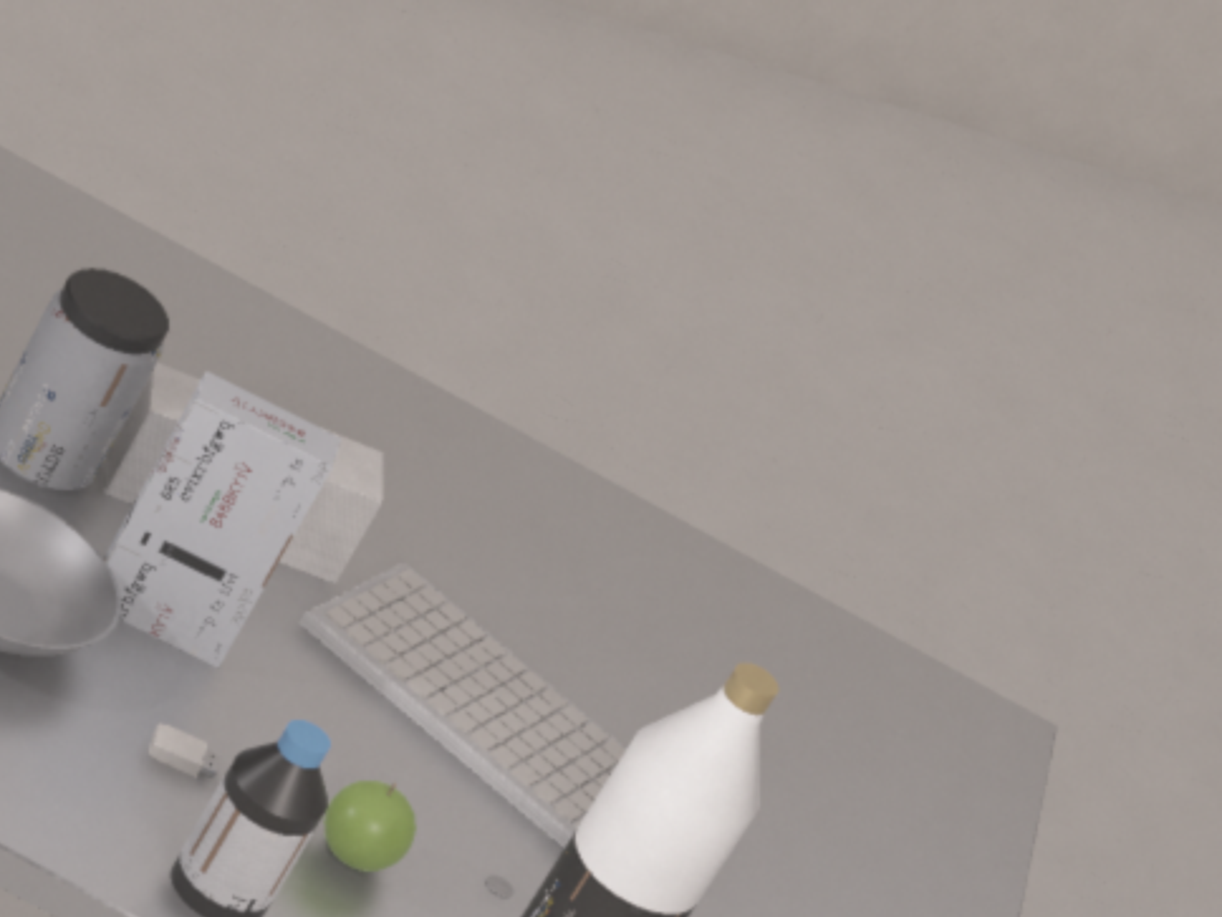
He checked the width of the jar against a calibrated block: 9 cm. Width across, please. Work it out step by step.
Real span: about 9.0 cm (from the question)
Answer: 9.0 cm
